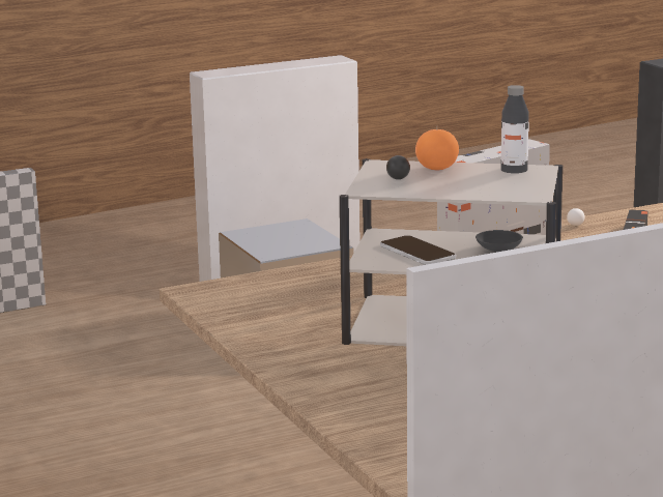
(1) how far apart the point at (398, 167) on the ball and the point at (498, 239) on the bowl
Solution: Straight line: 0.26 m.
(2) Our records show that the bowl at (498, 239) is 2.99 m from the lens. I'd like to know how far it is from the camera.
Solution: No need to estimate: it's 2.99 m.
